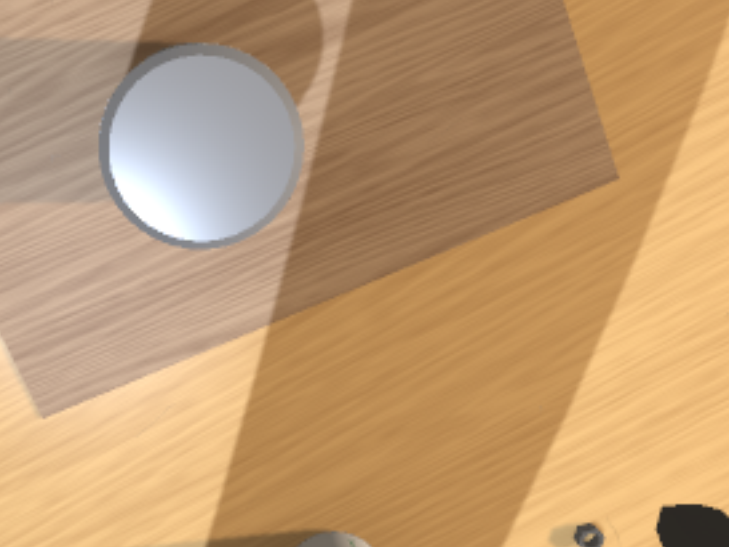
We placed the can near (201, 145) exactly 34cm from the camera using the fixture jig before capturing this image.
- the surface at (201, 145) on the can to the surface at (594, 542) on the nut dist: 35.8cm.
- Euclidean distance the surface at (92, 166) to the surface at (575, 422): 30.6cm.
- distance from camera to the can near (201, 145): 34cm.
